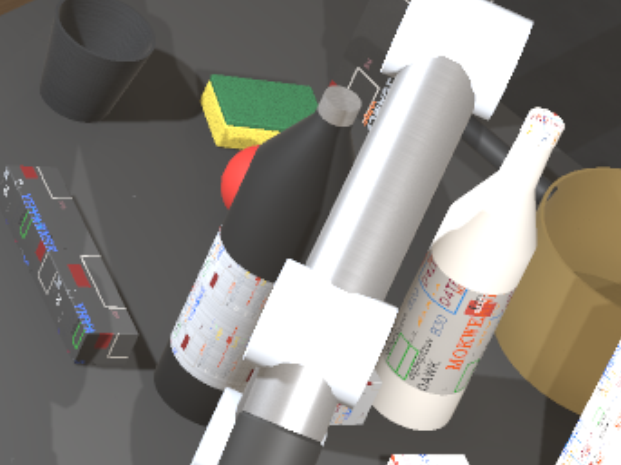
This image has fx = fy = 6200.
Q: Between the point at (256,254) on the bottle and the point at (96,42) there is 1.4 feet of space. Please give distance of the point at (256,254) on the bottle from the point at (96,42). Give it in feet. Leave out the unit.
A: 1.4
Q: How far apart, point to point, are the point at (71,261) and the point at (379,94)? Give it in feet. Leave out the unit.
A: 1.4
